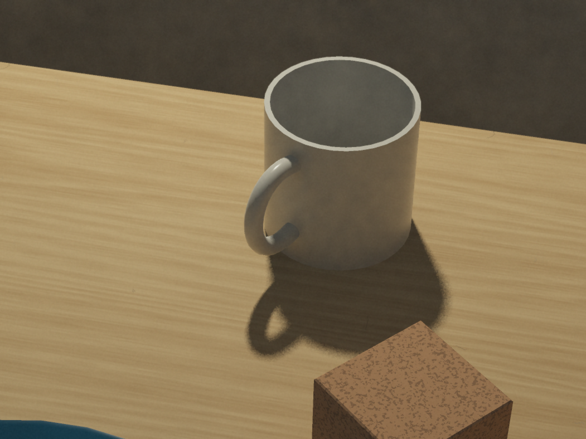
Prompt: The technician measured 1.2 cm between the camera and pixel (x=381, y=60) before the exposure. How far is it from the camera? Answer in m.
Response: Roughly 1.245 metres. The 1.2 cm figure must have the wrong number or unit.

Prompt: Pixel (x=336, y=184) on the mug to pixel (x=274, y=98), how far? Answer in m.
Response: 0.064 metres.

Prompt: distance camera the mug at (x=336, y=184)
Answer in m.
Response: 0.785 metres.

